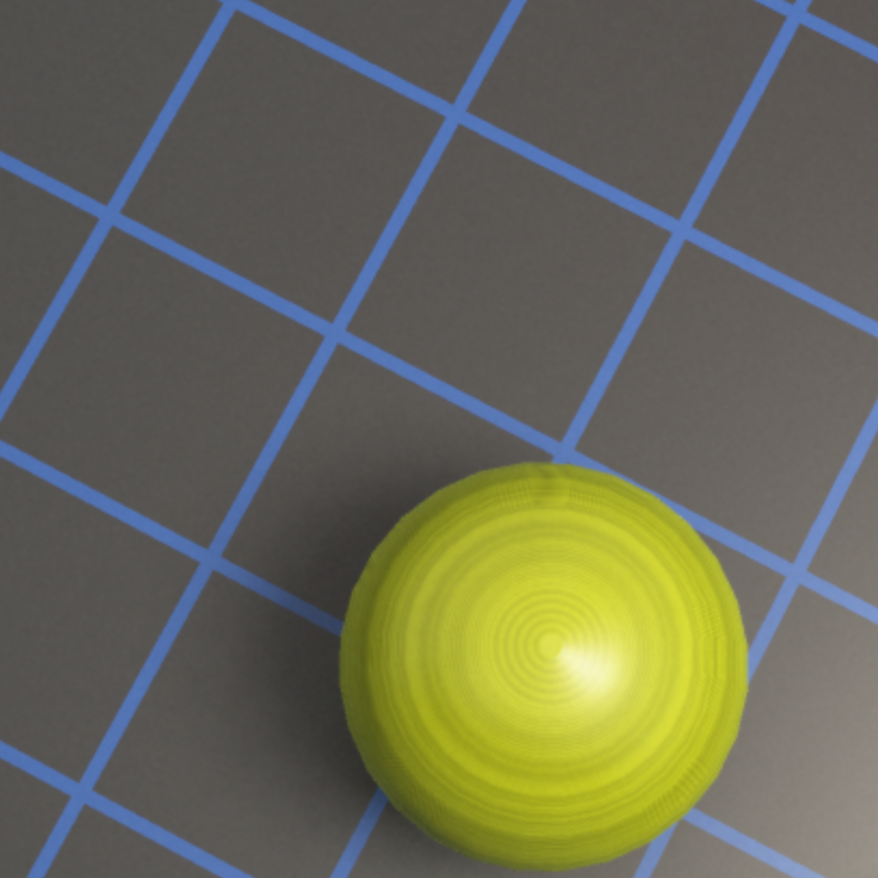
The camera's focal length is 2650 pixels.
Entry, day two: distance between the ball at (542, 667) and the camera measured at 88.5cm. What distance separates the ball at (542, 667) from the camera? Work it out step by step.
Depth = 88.5 cm, as given
No estimate is needed, so the answer is 88.5 cm.
